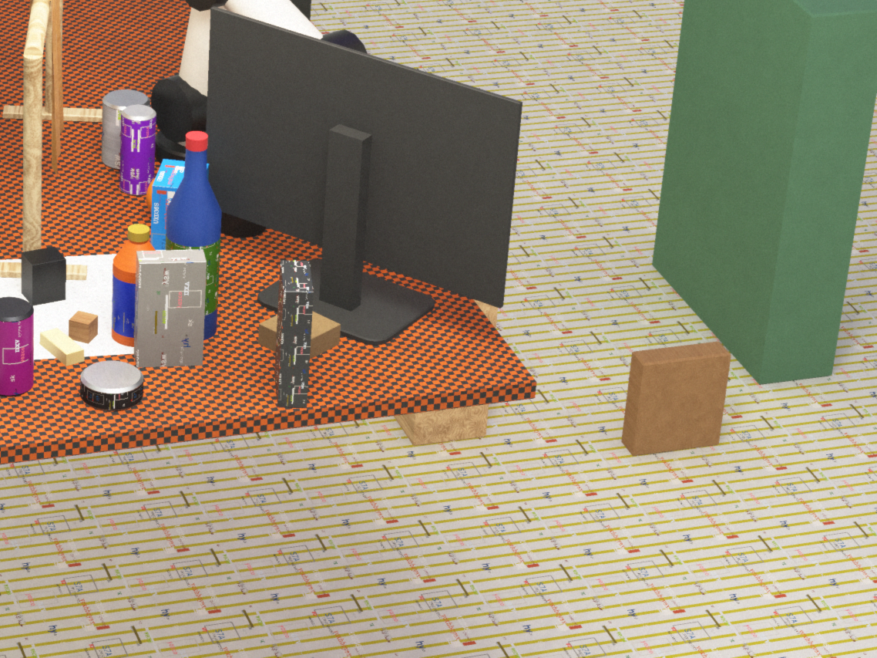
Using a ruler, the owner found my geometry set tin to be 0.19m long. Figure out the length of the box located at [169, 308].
Around 0.17m
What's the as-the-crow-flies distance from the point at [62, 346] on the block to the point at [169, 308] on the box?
Around 0.16m
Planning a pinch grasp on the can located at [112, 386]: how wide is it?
Around 0.08m
